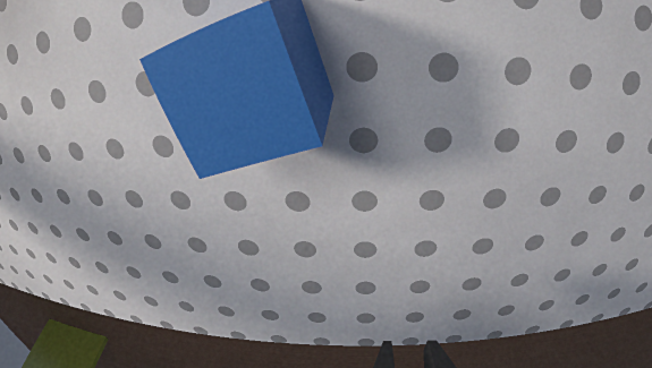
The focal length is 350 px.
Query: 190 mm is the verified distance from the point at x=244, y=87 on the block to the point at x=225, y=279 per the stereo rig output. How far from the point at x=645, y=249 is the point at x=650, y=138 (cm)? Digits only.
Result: 12.3
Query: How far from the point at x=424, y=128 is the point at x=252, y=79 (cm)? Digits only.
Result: 10.1
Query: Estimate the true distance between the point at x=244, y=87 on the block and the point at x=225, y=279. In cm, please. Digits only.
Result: 19
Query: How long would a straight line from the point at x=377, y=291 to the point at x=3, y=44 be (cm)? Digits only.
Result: 34
